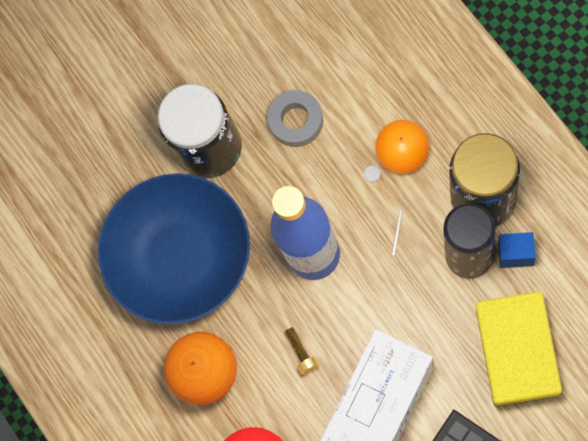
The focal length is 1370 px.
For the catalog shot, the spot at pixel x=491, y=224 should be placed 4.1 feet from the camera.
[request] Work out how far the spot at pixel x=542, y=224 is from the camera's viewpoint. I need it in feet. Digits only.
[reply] 5
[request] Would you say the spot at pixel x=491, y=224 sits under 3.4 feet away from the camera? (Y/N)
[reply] N
